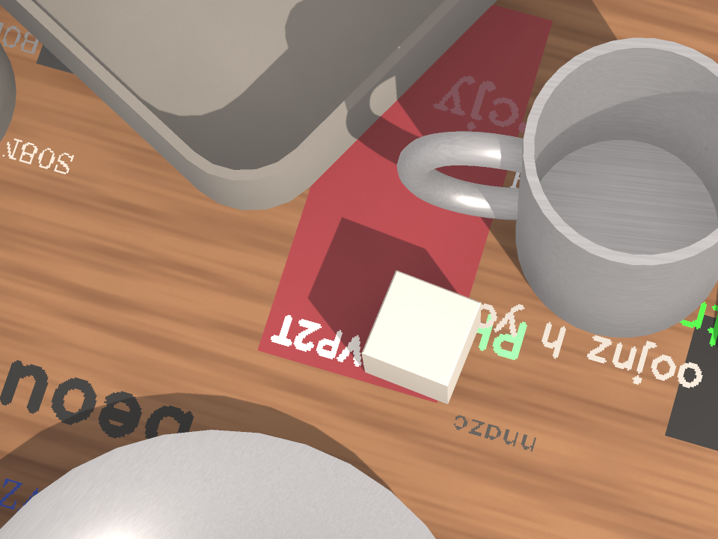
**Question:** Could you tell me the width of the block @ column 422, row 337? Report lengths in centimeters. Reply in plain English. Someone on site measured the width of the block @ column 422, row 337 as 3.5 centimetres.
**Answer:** The stated value is 3.5 centimetres.

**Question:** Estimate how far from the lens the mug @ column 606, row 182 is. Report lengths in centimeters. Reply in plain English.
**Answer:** Depth: 81.8 centimetres.

